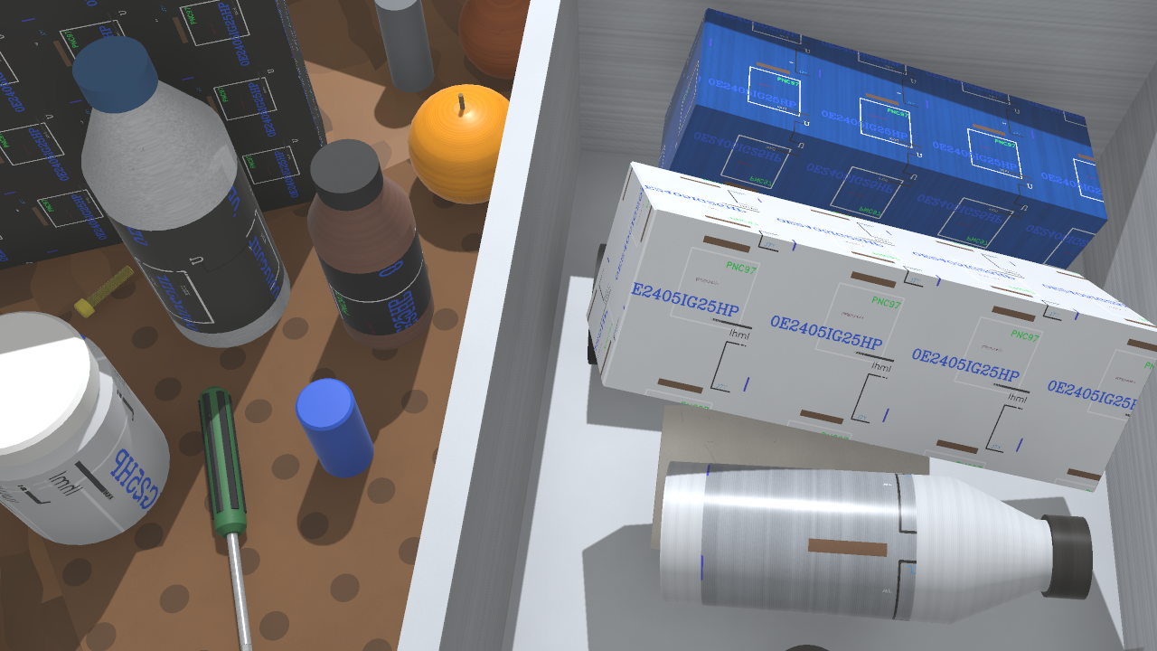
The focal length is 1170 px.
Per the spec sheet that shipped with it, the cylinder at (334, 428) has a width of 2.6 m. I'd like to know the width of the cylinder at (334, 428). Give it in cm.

That 2.6 m doesn't fit this picture. I'd estimate 2.6 centimetres.

